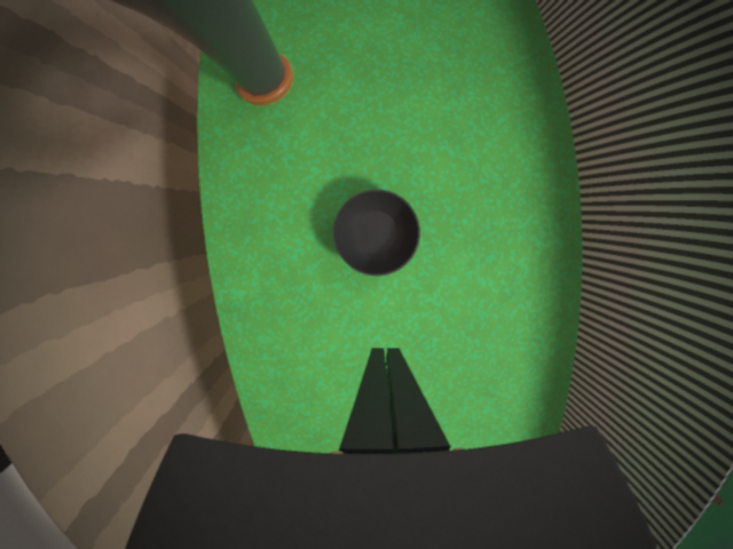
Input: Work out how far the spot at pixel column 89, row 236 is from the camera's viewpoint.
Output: 0.398 m
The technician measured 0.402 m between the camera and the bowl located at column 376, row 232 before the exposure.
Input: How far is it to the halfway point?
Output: 0.201 m
